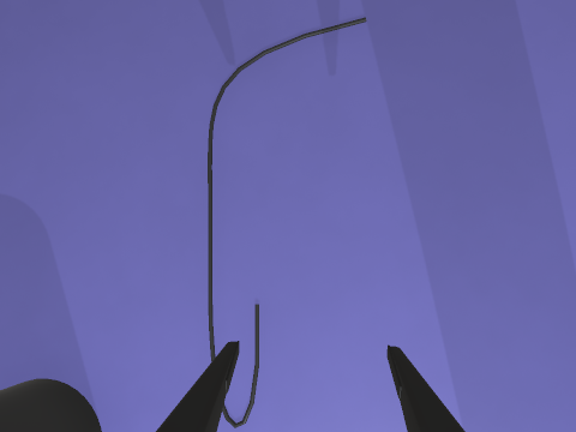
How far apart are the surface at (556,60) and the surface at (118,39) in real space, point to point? 11.9 inches
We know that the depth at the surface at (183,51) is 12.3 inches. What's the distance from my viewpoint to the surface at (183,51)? 12.3 inches
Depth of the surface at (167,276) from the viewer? 11.7 inches
